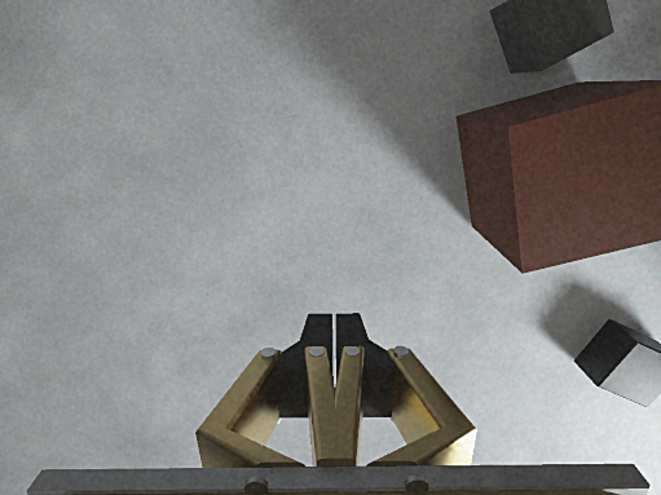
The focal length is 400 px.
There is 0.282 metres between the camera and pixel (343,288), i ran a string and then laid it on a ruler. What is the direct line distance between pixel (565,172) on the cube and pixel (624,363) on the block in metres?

0.174 metres

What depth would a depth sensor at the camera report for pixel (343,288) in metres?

0.282 metres

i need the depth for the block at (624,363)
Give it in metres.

0.274 metres

